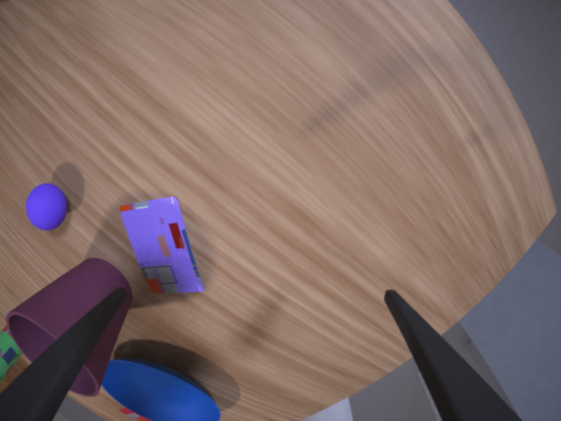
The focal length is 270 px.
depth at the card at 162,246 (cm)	20.3
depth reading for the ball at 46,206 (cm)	15.6
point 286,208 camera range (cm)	19.2
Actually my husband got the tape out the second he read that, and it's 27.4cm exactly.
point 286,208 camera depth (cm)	27.4
